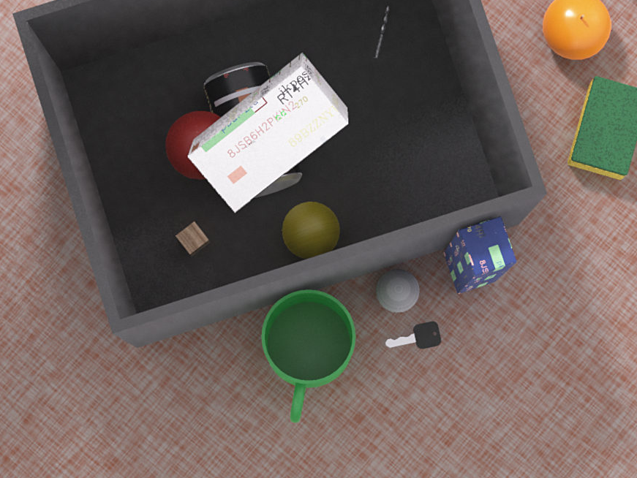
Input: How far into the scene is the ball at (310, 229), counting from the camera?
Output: The camera is 1.72 m from the ball at (310, 229).
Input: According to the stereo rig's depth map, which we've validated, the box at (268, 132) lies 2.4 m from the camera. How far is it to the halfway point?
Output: It works out to 1.2 m.
